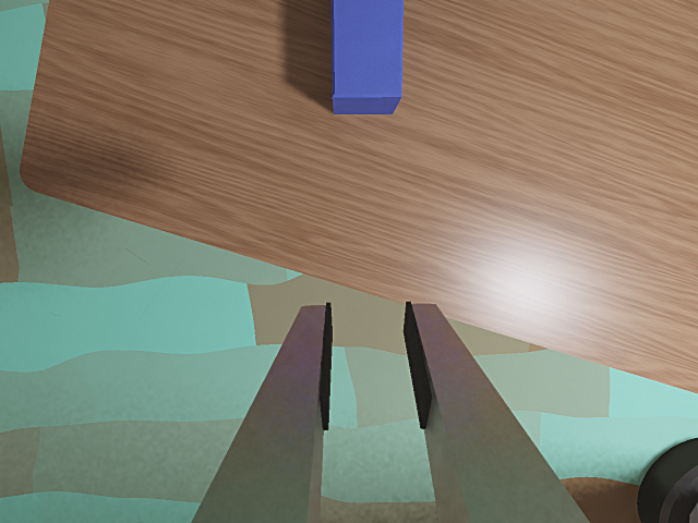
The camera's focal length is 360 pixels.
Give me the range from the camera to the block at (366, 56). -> 0.171 m from the camera.
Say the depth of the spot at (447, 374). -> Around 0.07 m.
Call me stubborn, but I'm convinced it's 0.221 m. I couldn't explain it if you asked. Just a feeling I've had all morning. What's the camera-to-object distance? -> That's 0.07 m.
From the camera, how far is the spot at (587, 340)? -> Depth: 0.232 m.
